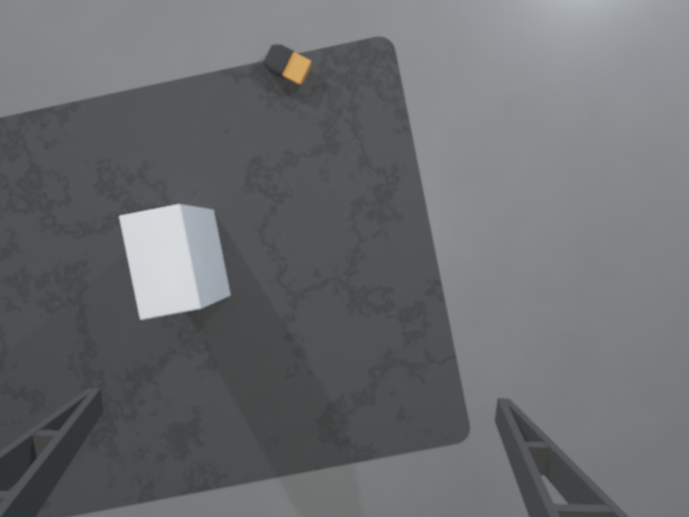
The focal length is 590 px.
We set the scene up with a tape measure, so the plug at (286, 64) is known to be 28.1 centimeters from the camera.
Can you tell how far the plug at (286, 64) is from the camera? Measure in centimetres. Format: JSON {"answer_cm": 28.1}
